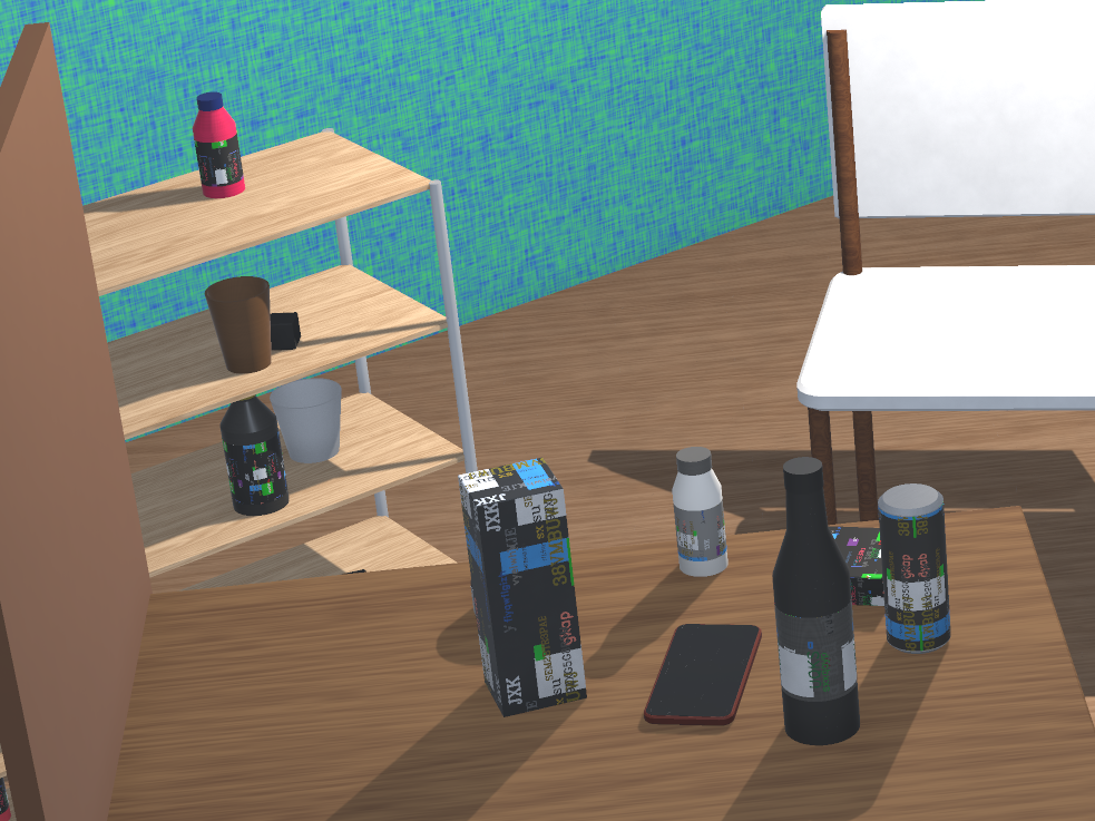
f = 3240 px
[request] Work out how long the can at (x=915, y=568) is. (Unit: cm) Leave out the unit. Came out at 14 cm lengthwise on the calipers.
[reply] 14
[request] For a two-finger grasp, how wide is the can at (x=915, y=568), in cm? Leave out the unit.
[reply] 5
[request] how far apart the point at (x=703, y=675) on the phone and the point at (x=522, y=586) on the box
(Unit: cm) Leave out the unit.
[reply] 17
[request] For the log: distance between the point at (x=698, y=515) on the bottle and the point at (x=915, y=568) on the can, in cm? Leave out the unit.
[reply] 24
